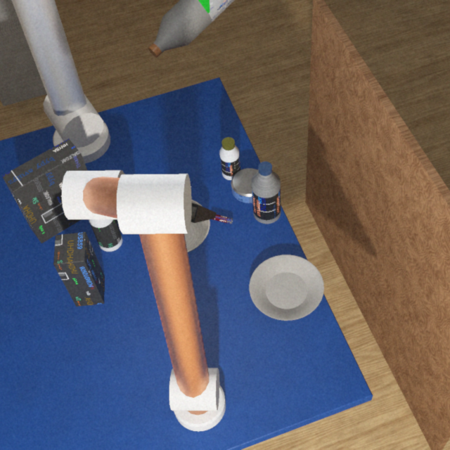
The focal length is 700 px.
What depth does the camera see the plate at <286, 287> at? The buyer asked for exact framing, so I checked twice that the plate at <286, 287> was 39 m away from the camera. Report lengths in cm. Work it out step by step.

39 m can't be right, so I'll go by the picture.
Real size ≈ 16.0 cm
Edges: (249, 287), (323, 287)
Size in the image = 323 - 249 = 74 px
Distance = focal length * real size / size in the image = 700 * 16.0 / 74 = 151.4 cm
